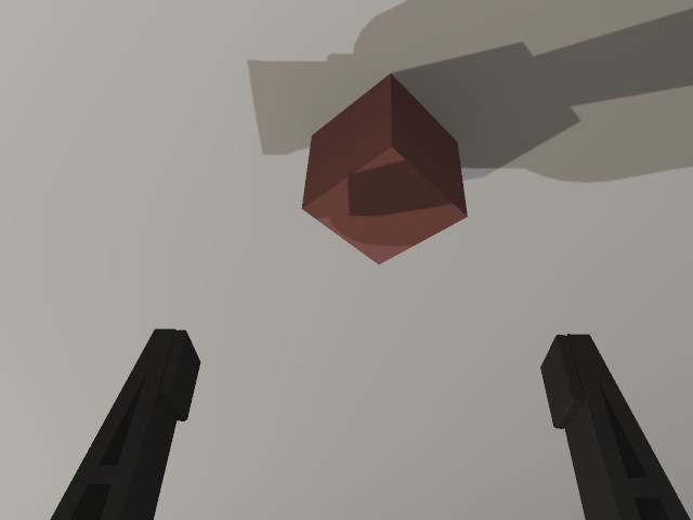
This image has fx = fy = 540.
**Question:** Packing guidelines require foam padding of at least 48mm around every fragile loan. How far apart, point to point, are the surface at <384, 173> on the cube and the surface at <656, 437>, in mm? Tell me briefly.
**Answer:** About 271 mm apart.

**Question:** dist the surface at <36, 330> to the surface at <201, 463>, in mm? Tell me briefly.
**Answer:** Roughly 172 mm.

